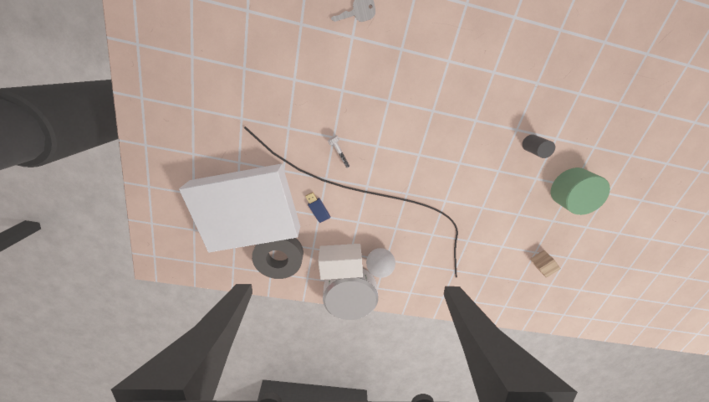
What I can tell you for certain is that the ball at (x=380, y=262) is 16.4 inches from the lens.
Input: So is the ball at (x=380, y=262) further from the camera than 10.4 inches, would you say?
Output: Yep
